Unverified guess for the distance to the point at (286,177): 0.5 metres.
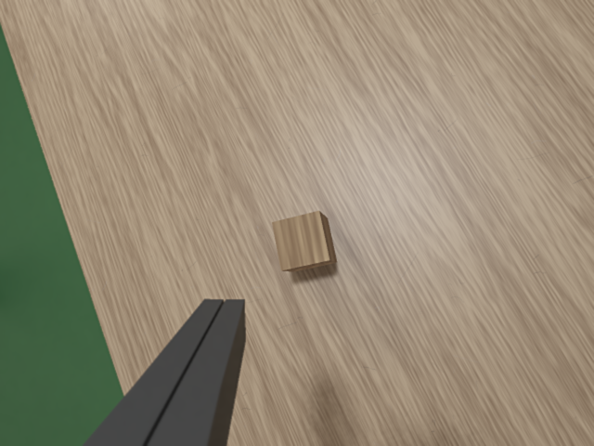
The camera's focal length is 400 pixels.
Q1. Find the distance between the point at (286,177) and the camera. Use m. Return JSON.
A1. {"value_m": 0.334}

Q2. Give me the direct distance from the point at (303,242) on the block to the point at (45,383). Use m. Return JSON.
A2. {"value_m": 1.521}

